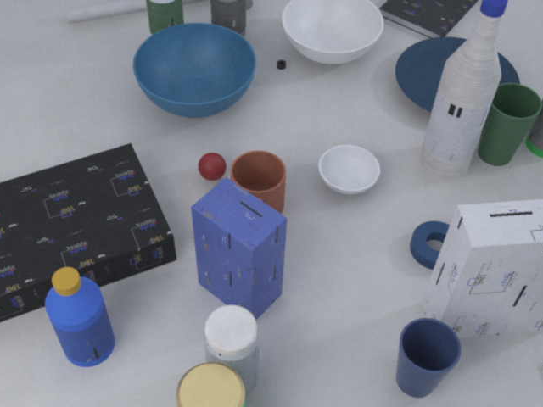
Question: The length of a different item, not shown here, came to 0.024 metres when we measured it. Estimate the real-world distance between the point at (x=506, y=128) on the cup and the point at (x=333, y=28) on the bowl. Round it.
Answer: Estimated: 0.41 metres.

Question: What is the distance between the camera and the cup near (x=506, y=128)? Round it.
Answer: Looks like 1.06 metres.

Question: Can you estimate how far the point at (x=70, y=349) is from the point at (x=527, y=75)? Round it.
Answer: Around 0.89 metres.

